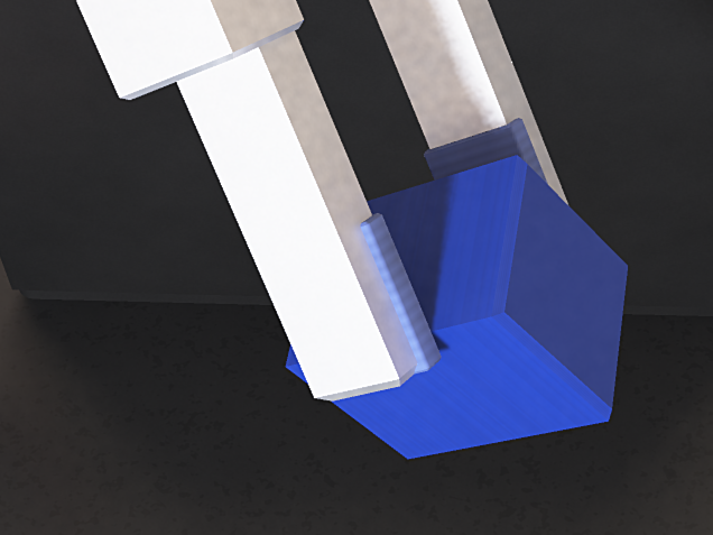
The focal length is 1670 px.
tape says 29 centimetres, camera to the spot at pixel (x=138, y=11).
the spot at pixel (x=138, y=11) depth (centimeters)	29
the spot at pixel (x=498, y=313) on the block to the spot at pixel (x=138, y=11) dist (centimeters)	8
